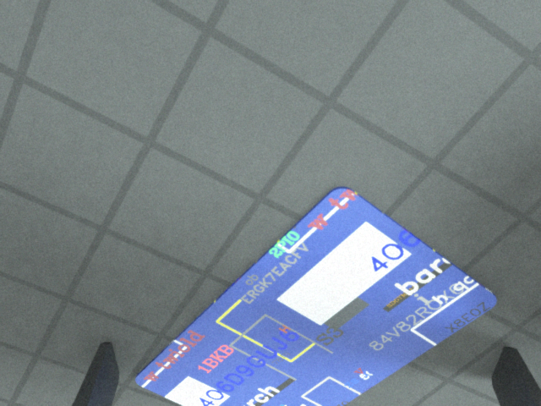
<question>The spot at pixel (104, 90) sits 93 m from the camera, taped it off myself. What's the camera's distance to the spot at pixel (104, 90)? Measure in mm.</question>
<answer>93 m can't be right. It looks like about 93 mm.</answer>
